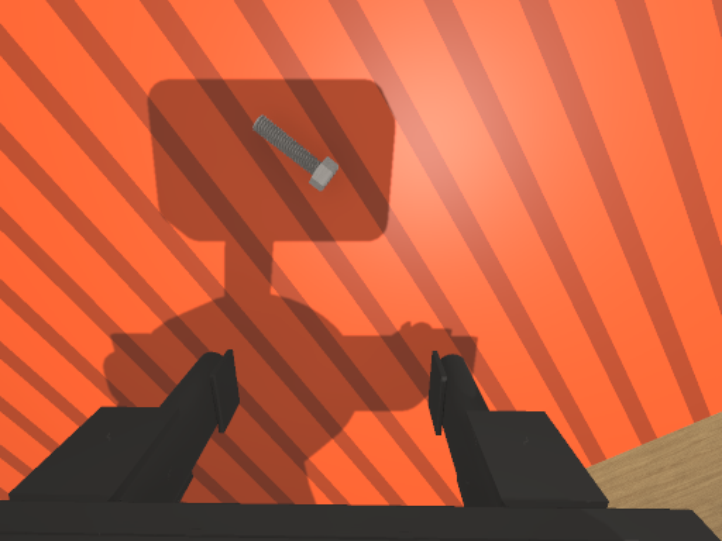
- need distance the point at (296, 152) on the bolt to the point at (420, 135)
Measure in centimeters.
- Measured in 3D, the distance from the point at (296, 152) on the bolt to the point at (420, 135) is 4.2 centimeters.
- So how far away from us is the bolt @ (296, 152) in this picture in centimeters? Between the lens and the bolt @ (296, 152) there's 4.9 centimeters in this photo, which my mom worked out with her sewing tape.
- Measured from the camera, the bolt @ (296, 152) is 4.9 centimeters away.
